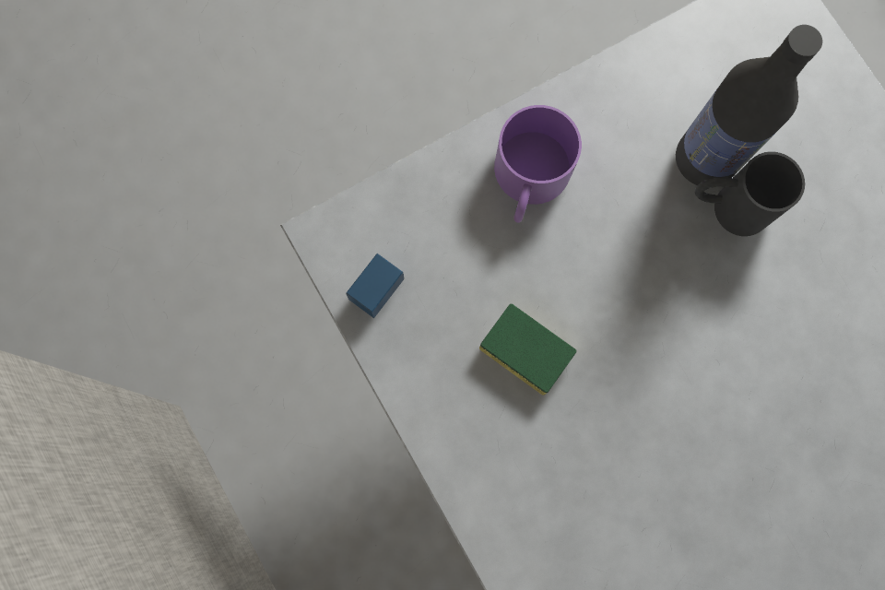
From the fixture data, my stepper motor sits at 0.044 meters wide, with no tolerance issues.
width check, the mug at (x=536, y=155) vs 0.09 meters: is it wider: Yes.
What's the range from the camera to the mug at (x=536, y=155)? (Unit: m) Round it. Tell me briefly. 1.11 meters from the camera.
